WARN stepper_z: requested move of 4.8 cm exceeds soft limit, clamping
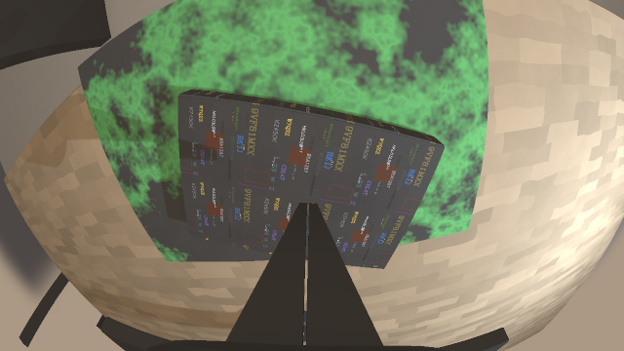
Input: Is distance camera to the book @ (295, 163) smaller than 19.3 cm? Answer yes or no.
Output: Yes
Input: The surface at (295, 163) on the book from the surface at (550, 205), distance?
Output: Around 31.9 cm
